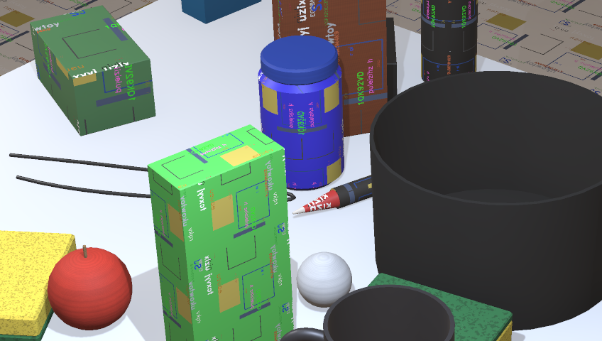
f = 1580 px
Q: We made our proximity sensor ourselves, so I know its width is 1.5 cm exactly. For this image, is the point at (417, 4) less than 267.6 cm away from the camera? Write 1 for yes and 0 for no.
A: 0
